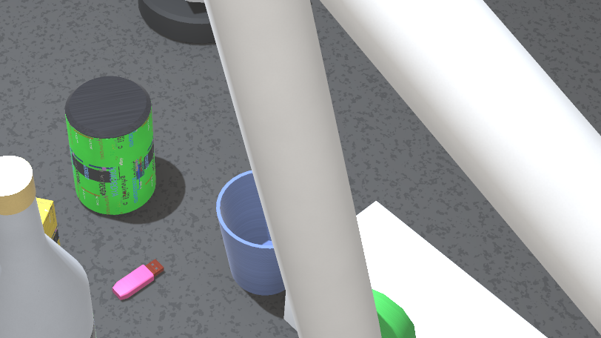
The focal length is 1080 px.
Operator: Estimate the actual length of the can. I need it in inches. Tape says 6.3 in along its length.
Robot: 6.3
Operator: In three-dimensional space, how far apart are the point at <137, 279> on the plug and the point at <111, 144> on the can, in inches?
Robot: 5.8
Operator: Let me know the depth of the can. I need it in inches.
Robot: 45.1
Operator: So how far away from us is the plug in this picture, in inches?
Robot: 45.4
